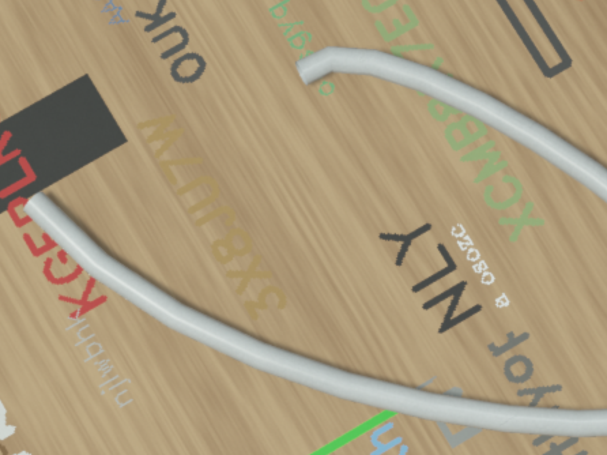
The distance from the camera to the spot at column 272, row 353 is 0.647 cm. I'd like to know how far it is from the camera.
0.647 cm can't be right. It looks like about 0.647 m.
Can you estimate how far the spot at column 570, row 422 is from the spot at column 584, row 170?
about 0.063 m
